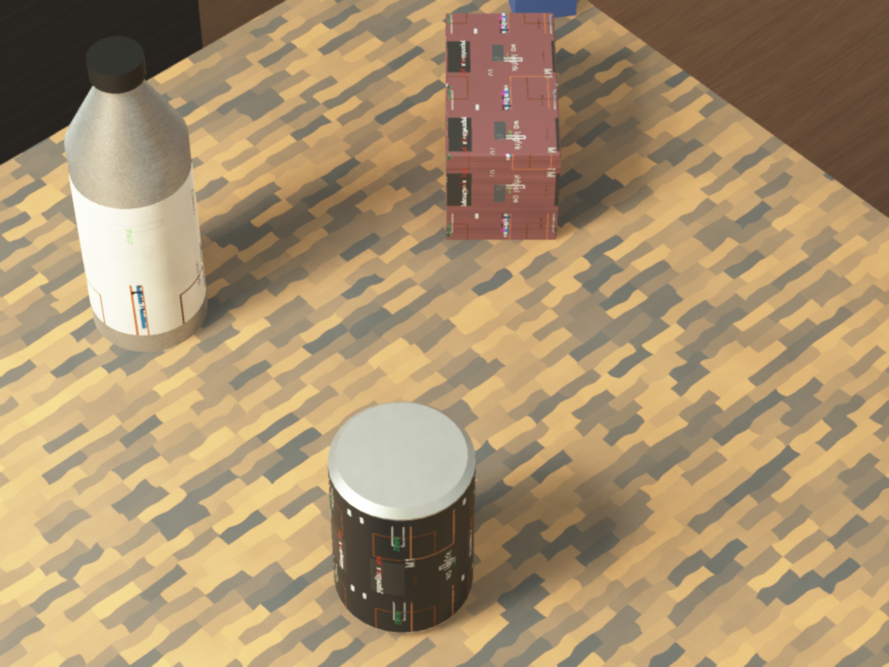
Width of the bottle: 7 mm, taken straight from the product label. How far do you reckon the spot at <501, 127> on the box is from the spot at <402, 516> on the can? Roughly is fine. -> 31 centimeters
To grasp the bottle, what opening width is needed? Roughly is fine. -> 7 mm can't be right. It looks like about 7 centimeters.
